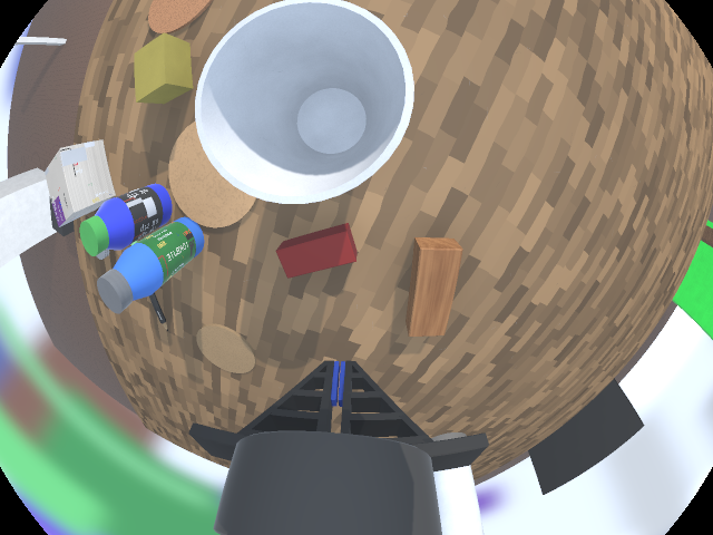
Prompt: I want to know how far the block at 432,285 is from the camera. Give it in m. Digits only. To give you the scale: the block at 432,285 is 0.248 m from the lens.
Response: 0.248

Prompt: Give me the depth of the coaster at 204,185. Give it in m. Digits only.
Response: 0.23

